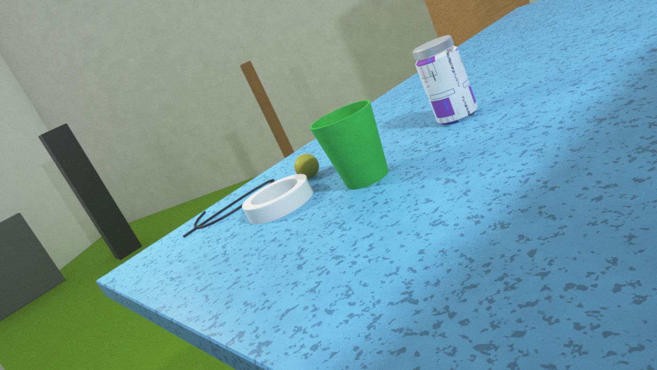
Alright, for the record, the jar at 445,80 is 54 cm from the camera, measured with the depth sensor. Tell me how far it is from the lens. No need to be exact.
54 cm.
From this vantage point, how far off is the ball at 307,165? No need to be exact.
59 cm.
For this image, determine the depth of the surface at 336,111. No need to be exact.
53 cm.
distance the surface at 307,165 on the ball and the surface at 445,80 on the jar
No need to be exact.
18 cm.
